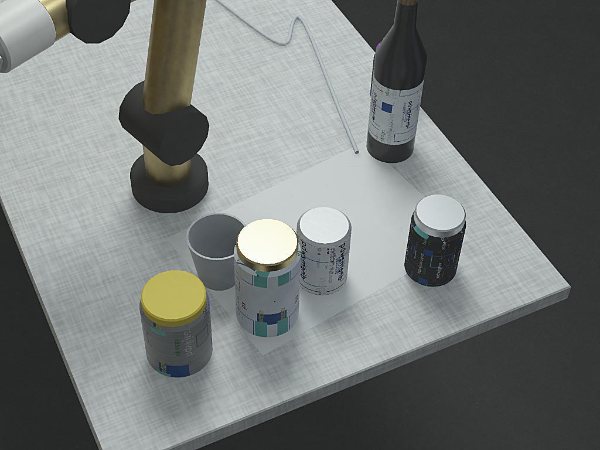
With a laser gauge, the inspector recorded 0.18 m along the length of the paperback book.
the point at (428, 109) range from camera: 2.83 m.
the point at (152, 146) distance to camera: 1.44 m.
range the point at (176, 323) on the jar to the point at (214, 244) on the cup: 0.23 m.
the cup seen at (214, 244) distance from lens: 1.47 m.
